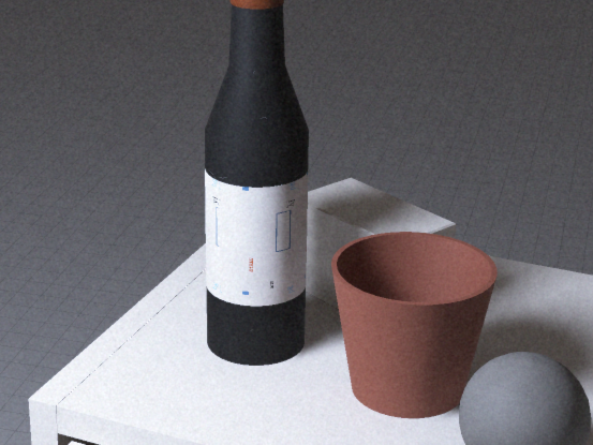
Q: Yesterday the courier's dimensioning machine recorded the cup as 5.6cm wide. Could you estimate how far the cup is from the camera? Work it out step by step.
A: Actual size ≈ 5.6 cm (given)
Edges: (341, 324), (482, 324)
Size in the image = 482 - 341 = 141 px
Focal length ≈ 1390 px
Distance = focal length * actual size / size in the image = 1390 * 5.6 / 141 = 55.2 cm
